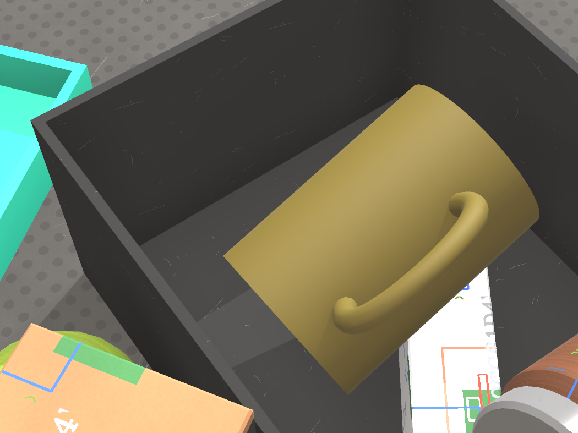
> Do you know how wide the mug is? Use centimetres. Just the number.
7.7
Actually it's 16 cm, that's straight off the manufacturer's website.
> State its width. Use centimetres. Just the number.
16
